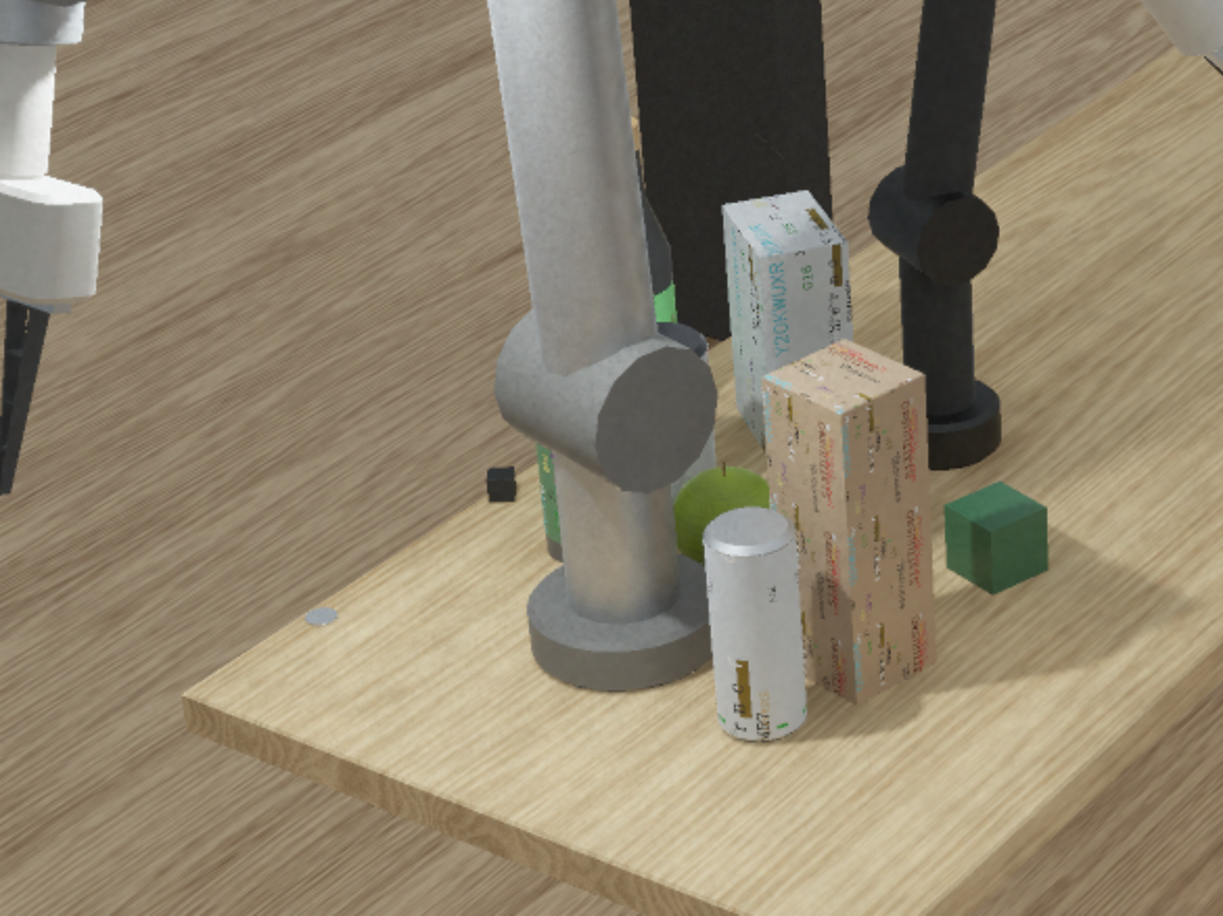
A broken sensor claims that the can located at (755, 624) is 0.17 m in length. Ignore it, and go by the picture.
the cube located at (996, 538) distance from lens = 2.1 m
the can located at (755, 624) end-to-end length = 0.14 m
